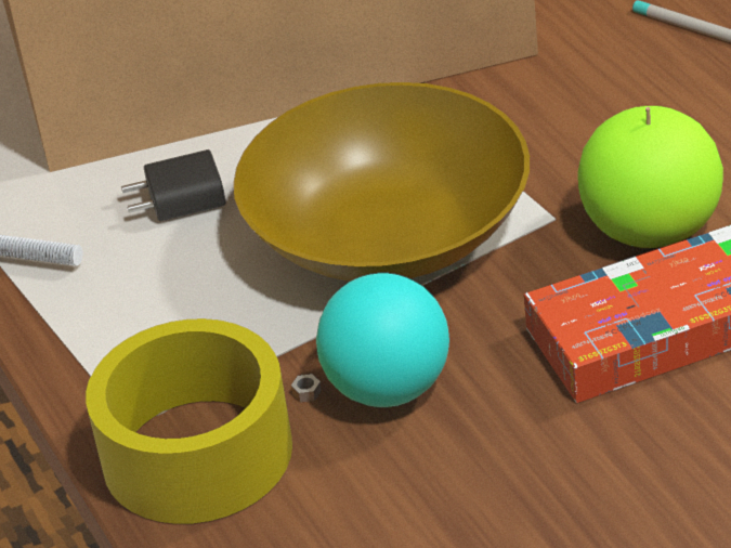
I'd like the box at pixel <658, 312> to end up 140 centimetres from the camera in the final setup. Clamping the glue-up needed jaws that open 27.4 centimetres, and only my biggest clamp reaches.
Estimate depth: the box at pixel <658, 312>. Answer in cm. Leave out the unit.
115.8
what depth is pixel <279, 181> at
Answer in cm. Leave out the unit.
127.8
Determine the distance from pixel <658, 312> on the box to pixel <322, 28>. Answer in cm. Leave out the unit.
29.3
